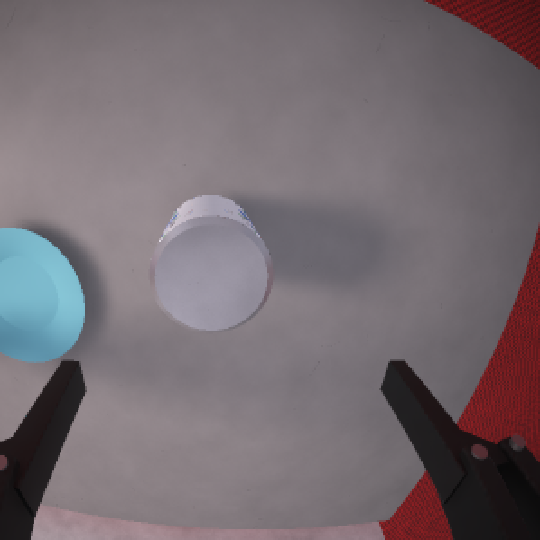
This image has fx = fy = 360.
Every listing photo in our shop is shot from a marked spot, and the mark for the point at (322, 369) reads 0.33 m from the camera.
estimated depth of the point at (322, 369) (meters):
0.33
